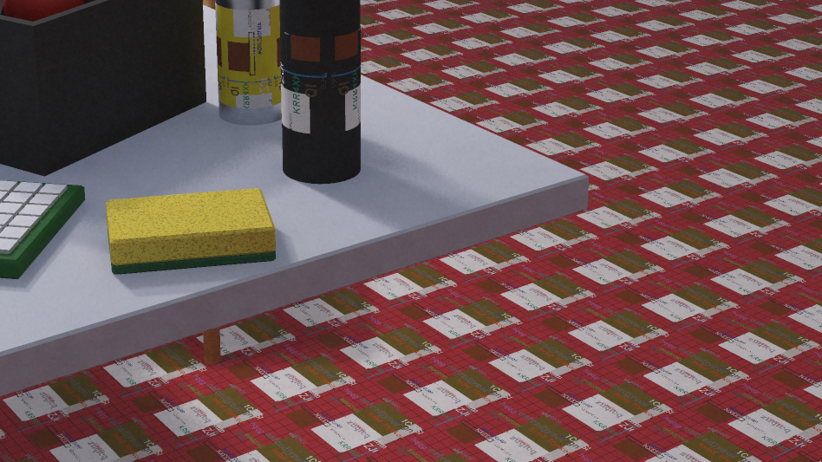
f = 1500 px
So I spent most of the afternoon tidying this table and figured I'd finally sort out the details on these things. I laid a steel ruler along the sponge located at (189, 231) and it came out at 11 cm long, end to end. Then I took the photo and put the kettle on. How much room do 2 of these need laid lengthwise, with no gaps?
Going by the figure you gave, it's 22 cm.
